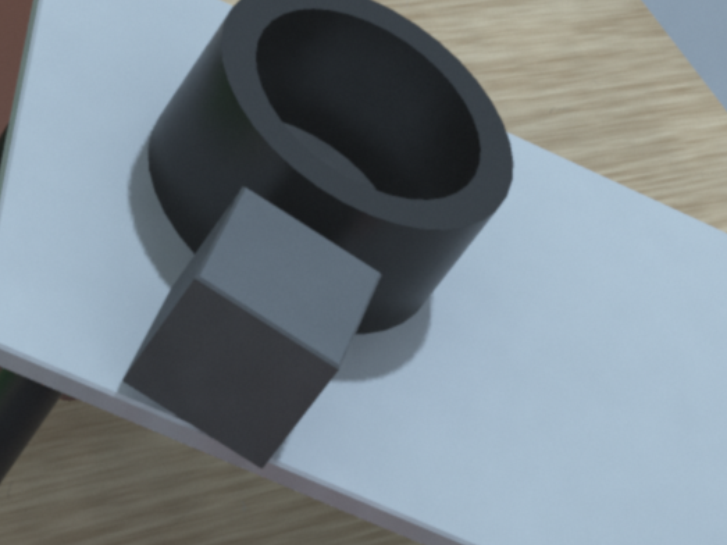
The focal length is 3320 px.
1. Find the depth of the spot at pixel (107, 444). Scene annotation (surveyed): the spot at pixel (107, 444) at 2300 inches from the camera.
It looks closer to 42.7 inches, so I'd double-check that 2300 inches.
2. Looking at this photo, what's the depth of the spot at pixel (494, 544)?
37.6 inches.
